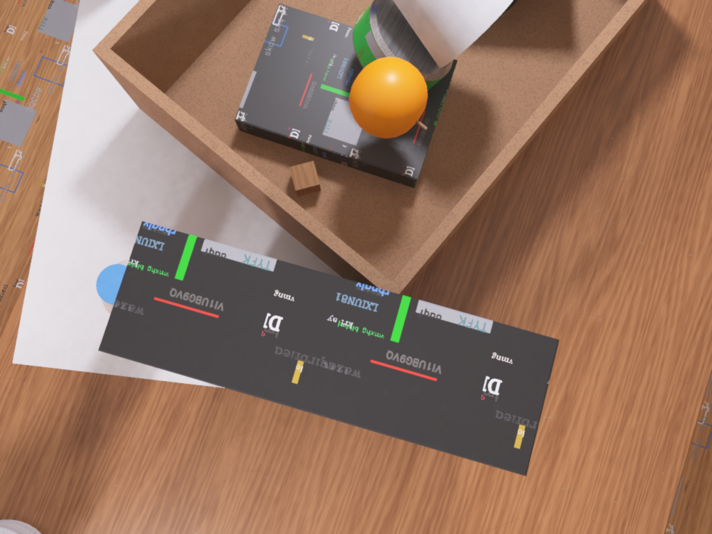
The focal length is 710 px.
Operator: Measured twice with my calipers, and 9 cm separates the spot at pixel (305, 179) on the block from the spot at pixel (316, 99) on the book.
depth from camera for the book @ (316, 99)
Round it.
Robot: 79 cm
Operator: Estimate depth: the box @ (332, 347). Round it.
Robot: 40 cm
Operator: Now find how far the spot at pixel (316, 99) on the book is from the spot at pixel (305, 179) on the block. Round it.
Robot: 9 cm
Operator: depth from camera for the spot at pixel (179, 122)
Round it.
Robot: 67 cm
